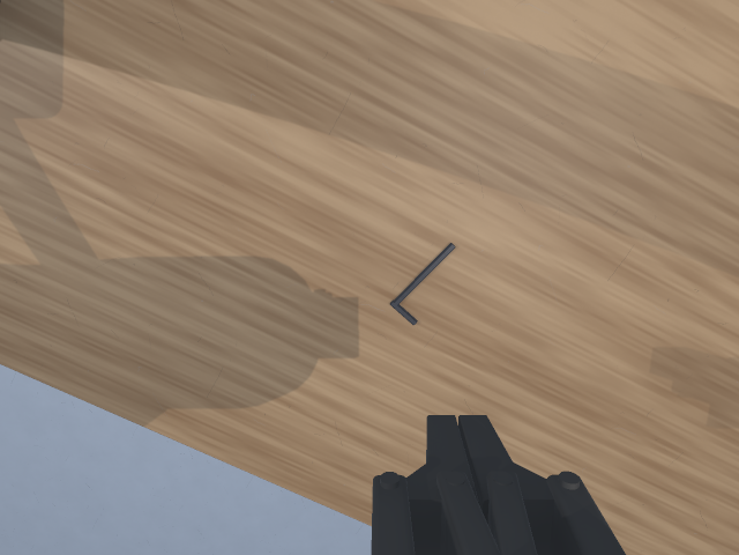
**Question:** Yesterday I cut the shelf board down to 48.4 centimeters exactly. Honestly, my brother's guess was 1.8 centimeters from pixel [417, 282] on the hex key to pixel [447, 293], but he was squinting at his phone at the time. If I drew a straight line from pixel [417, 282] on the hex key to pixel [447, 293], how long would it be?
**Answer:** The distance is about 2.1 centimeters.

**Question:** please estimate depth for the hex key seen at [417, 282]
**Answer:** Somewhere near 30.6 centimeters.

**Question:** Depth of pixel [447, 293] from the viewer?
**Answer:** It's 31.1 centimeters away.

